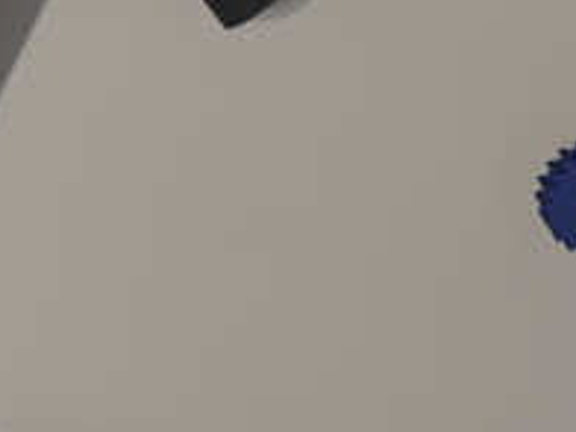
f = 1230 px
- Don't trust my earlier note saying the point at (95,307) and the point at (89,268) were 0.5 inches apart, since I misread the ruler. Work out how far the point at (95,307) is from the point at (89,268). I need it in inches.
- About 0.6 inches, straight-line.
